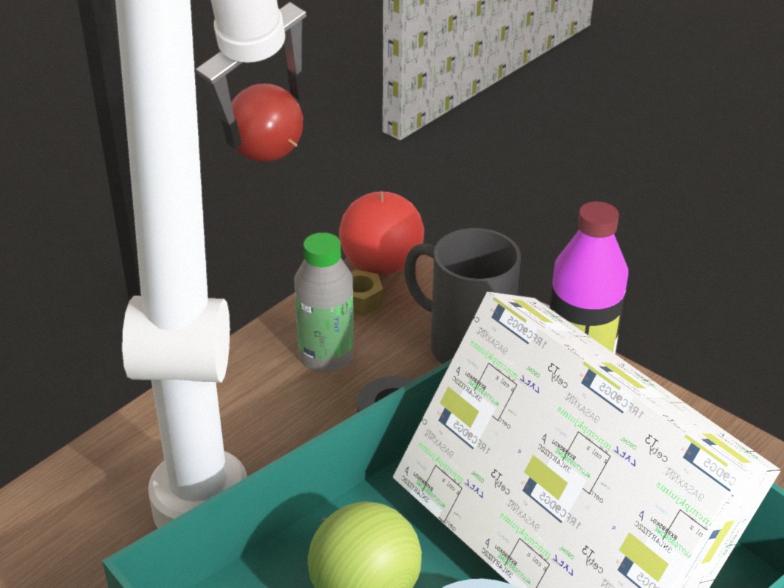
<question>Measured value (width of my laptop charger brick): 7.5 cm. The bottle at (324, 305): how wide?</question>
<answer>about 4.7 cm</answer>
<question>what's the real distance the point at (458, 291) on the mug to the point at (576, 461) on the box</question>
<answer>about 23.1 cm</answer>
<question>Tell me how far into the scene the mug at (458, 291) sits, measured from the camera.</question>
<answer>about 99.8 cm</answer>
